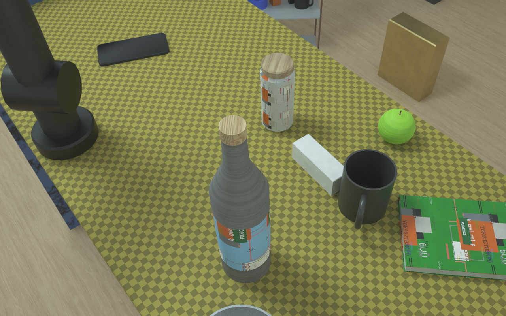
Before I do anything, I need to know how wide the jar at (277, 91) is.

~5.9 cm.

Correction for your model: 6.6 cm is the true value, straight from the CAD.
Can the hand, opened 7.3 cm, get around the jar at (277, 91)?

Yes.

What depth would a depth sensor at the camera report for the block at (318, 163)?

~91.7 cm.

